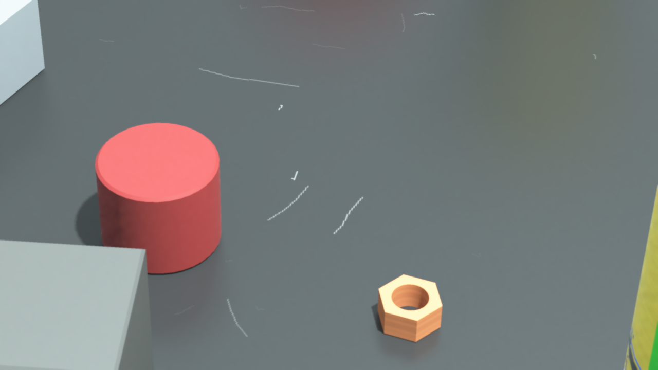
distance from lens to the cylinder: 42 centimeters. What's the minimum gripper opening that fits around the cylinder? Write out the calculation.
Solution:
Depth: about 42.0 cm (your figure)
Endpoints: (98, 200), (220, 196)
Size in pixels = sqrt((220 - 98)^2 + (200 - 196)^2) = 122 px
Focal length: about 1730 px
Physical size = depth * size in pixels / focal length = 42.0 * 122 / 1730 = 3.0 cm
